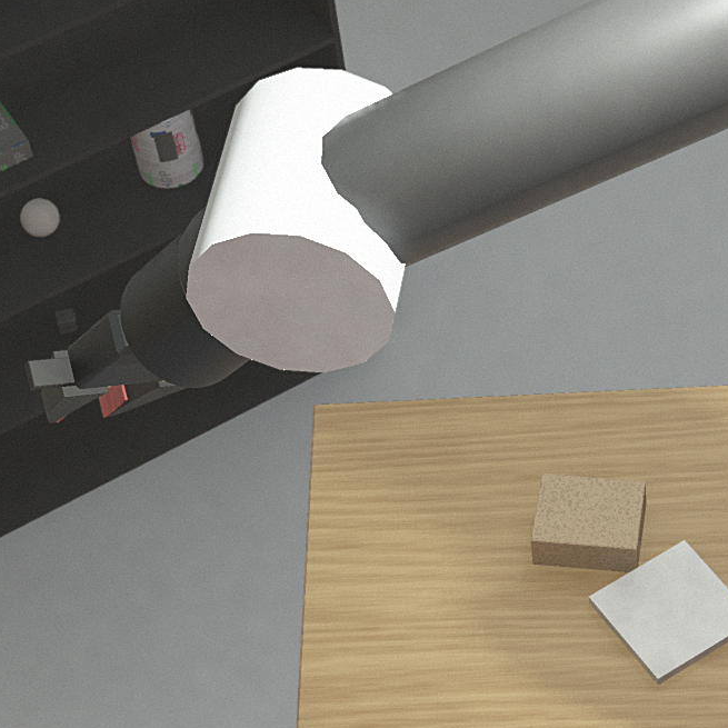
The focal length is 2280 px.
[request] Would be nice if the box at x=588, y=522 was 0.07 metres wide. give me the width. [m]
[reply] 0.08 metres
